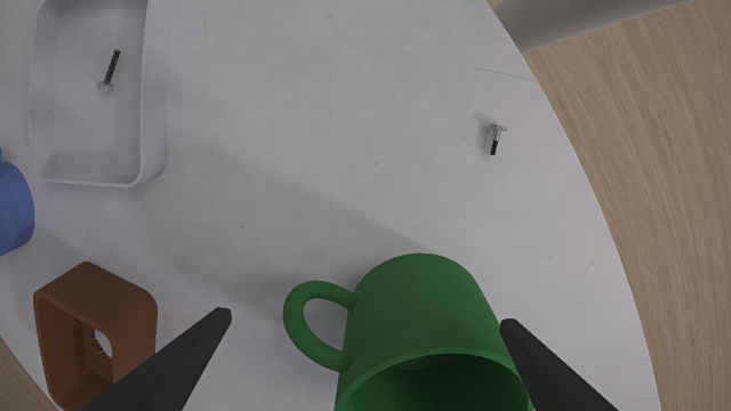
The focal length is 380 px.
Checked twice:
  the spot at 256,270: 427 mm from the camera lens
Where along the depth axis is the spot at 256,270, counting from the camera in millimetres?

427

